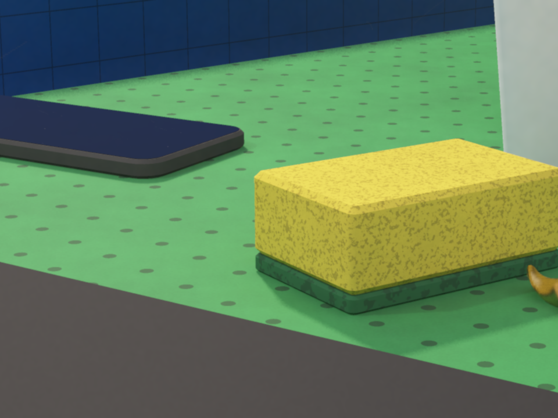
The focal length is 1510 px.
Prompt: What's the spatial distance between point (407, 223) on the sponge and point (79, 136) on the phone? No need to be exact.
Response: 24 centimeters

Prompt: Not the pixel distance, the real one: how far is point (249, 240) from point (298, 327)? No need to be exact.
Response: 9 centimeters

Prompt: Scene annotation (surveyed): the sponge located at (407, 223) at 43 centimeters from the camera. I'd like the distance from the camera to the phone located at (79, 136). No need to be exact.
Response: 62 centimeters

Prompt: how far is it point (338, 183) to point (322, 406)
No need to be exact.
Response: 12 centimeters

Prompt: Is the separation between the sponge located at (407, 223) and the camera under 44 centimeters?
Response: yes

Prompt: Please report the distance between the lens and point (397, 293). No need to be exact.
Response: 43 centimeters

